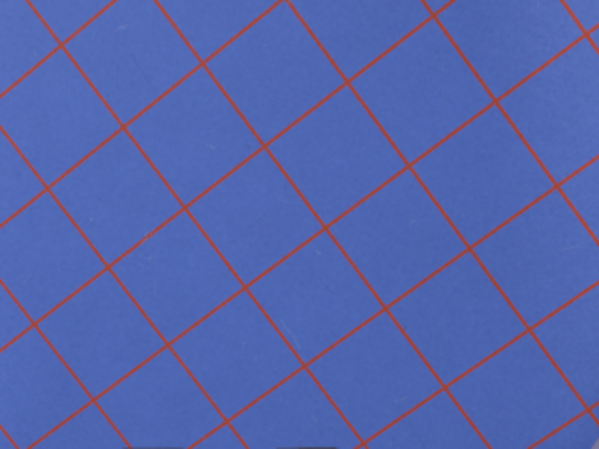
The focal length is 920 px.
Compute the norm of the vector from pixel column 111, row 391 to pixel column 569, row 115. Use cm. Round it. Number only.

22

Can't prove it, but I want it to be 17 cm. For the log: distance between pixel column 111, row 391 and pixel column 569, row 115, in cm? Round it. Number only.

22

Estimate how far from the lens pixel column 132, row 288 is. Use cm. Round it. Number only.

38

